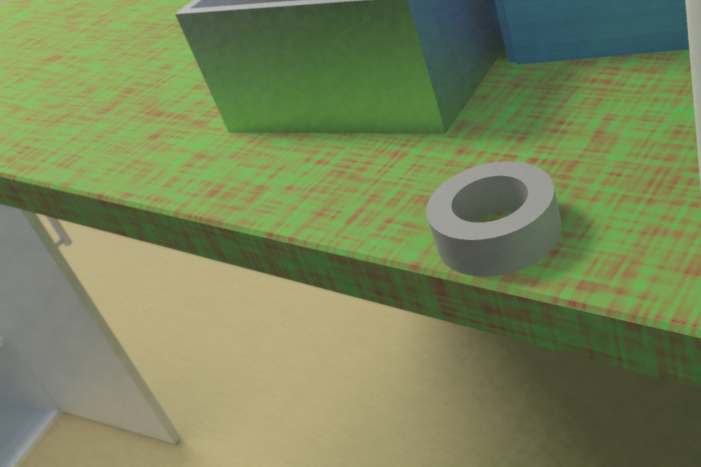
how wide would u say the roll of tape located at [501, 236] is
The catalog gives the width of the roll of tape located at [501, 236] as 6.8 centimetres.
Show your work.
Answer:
Real size ≈ 6.8 cm (as stated)
Answer: 6.8 cm
